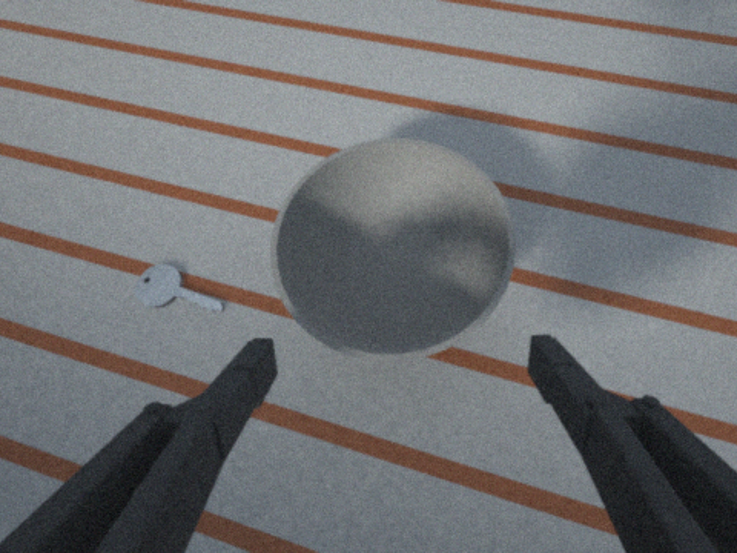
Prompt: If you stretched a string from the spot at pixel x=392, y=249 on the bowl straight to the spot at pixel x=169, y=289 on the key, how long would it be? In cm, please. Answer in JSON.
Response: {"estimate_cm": 13.1}

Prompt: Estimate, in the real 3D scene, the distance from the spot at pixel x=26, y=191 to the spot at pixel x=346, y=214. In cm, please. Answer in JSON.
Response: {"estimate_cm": 22}

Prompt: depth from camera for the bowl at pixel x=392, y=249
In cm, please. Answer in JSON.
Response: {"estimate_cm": 21.9}

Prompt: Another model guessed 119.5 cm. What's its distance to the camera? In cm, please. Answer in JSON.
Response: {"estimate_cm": 21.9}

